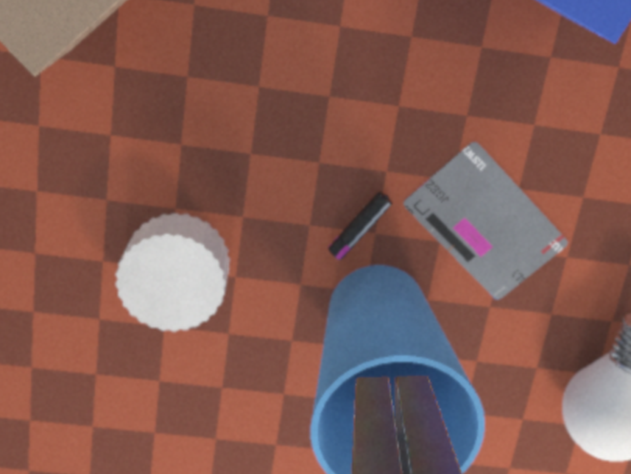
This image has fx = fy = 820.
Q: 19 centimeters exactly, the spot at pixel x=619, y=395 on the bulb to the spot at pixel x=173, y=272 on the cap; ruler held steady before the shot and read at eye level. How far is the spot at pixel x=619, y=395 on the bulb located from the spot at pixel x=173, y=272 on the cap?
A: 19 centimeters
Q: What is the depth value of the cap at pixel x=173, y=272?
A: about 32.9 centimeters
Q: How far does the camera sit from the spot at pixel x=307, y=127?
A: about 32.7 centimeters
